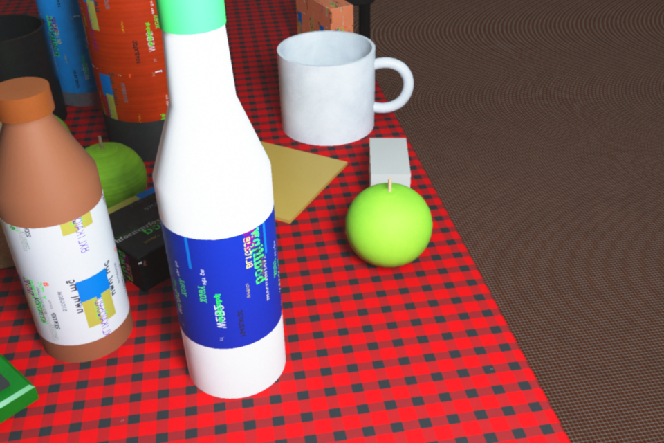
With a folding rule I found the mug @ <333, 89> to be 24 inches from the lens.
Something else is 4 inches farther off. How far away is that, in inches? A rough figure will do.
28 inches

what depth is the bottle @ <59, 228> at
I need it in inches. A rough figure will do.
about 15 inches

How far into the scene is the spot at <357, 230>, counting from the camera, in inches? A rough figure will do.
about 18 inches

